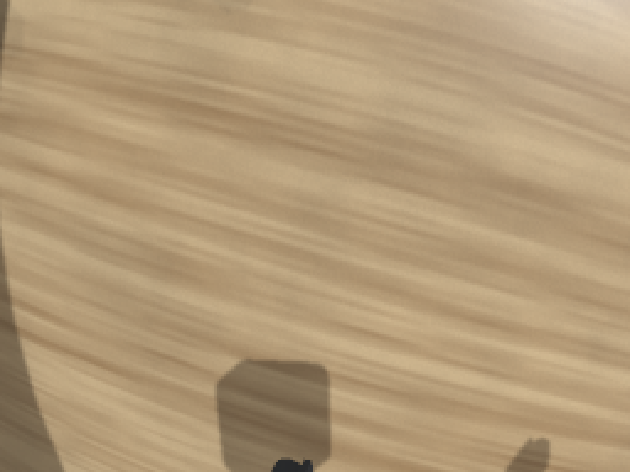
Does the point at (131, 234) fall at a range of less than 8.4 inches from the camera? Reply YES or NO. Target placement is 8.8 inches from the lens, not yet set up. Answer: YES
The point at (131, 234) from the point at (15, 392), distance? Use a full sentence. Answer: The point at (131, 234) and the point at (15, 392) are 3.6 inches apart.
